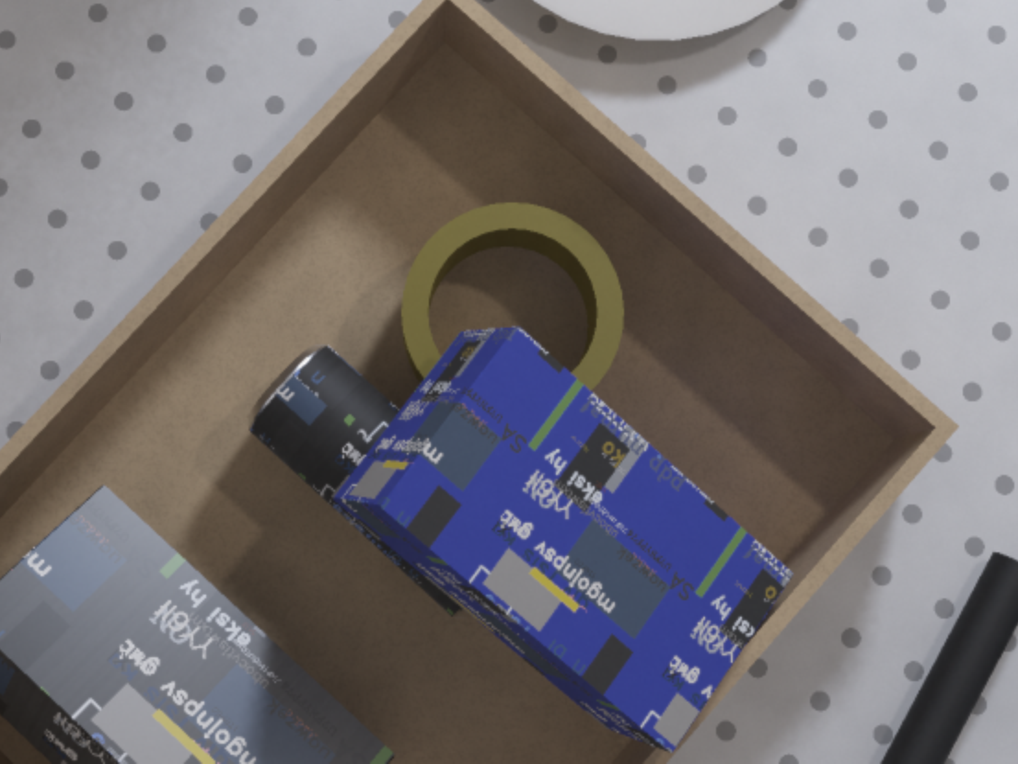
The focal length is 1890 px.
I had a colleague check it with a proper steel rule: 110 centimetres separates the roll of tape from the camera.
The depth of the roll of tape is 110 centimetres.
